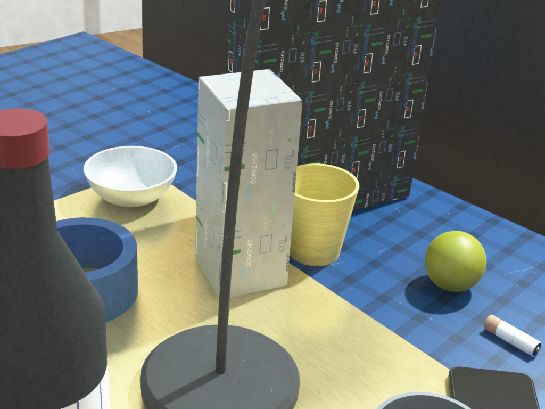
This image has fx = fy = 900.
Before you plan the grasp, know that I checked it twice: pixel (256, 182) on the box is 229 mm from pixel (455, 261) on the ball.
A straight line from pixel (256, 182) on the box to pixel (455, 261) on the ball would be 229 mm long.
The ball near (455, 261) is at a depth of 937 mm.
